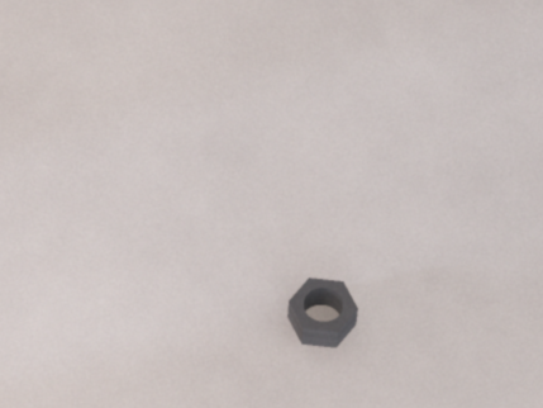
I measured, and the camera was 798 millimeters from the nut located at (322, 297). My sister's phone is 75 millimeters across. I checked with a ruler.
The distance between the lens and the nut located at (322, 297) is 798 millimeters.
